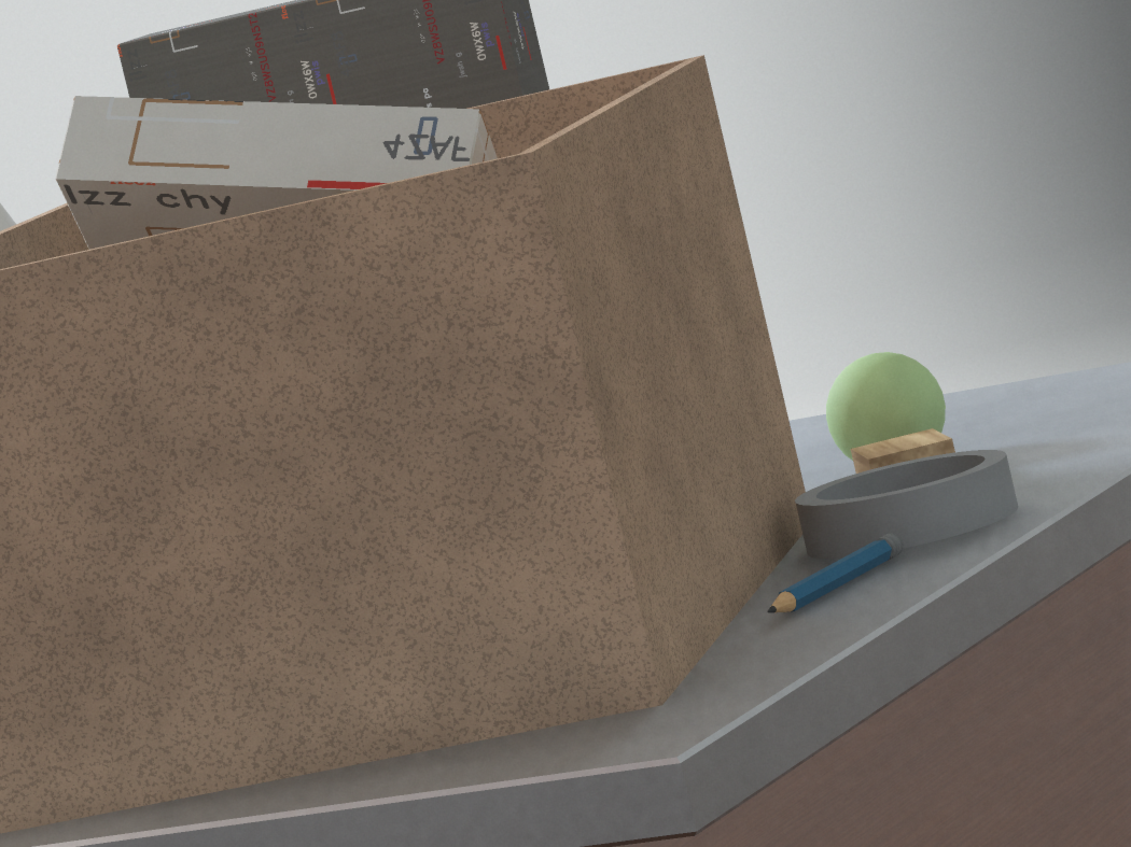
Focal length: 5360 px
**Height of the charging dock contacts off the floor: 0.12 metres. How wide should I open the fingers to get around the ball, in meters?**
0.05

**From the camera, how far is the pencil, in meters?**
2.25

